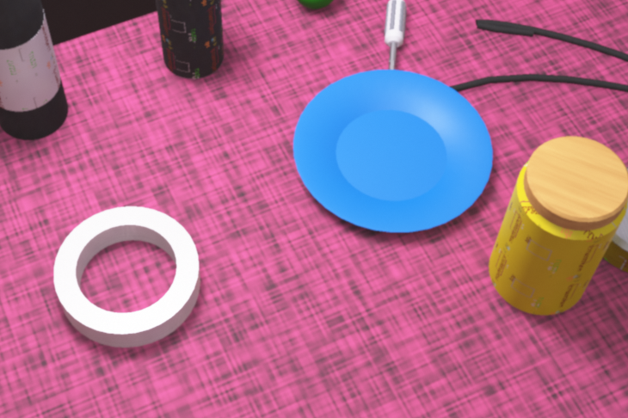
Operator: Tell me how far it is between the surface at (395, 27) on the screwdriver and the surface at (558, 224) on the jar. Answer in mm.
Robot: 298
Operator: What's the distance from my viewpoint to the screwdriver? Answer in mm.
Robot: 934
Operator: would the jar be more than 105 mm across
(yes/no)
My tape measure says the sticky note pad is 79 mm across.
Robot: No.
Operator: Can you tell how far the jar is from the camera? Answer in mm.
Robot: 699
